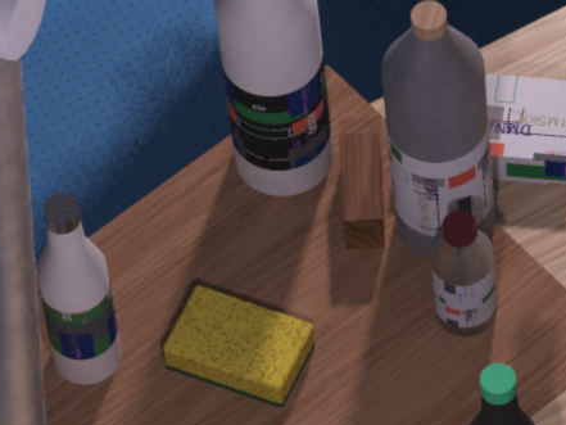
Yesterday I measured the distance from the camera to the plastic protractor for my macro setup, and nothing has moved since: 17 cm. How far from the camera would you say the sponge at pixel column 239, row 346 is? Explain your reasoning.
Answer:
Real size ≈ 8.0 cm
Opposite edges: (224, 388), (253, 303)
Size in pixels = √((253 − 224)² + (388 − 303)²) = 90 px
Focal length ≈ 6000 px
Distance from the camera = focal length × real size / size in pixels = 6000 × 8.0 / 90 = 533.3 cm
